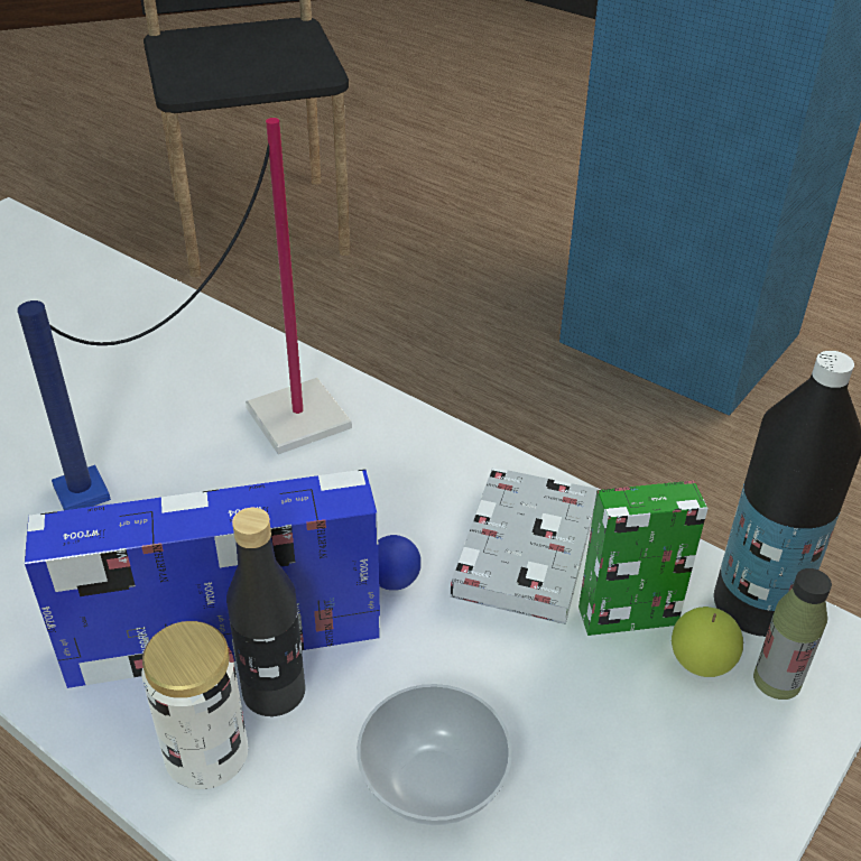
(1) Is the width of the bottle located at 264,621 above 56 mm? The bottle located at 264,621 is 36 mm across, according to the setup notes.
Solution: No
